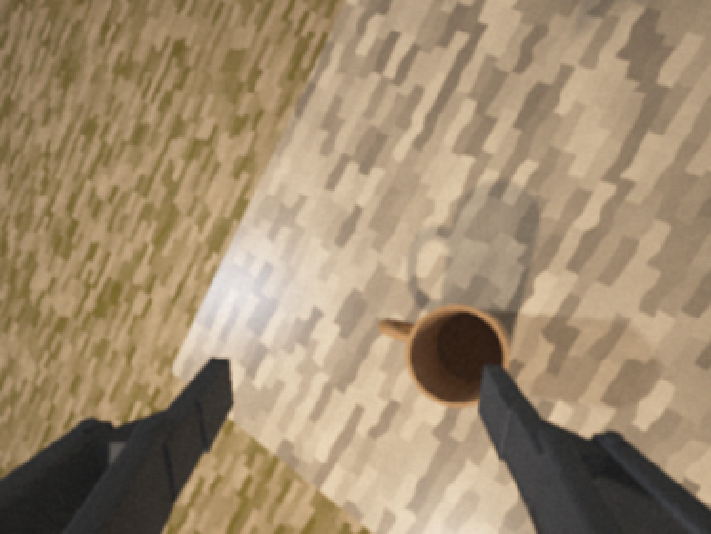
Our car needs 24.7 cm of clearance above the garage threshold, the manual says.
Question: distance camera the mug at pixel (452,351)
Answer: 36.7 cm

